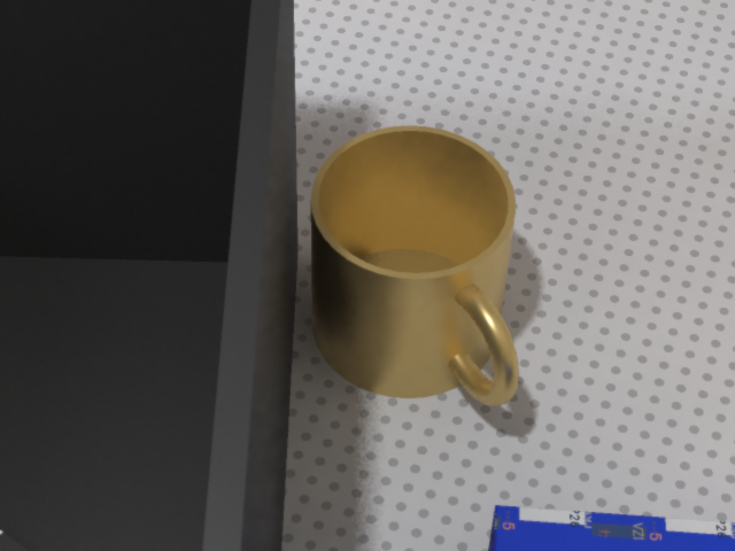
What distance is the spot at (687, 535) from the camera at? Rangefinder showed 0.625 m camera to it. 0.625 m
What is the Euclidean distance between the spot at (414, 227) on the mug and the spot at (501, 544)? About 0.173 m
